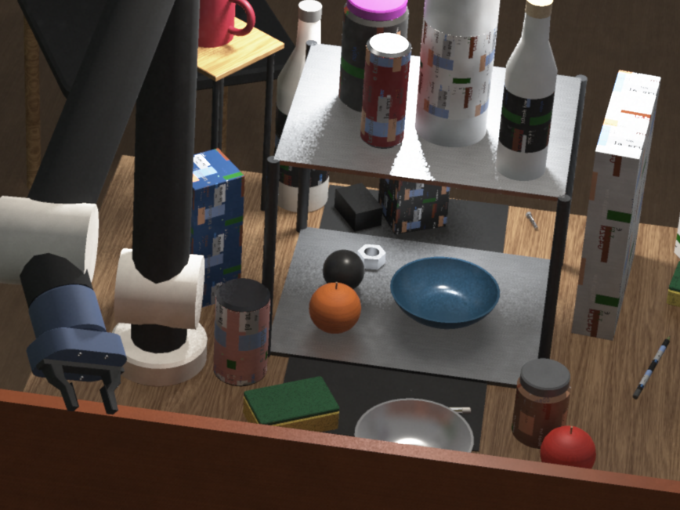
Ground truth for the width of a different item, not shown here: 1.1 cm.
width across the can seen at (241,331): 6 cm
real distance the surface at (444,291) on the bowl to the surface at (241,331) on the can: 34 cm
